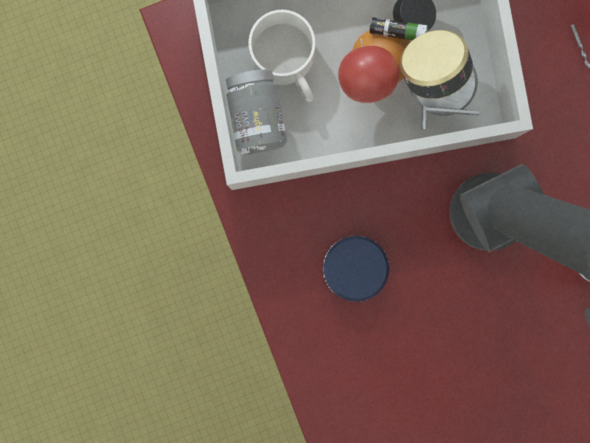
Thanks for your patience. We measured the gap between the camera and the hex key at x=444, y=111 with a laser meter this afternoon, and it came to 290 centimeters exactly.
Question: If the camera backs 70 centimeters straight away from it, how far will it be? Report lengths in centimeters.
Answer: 360 centimeters

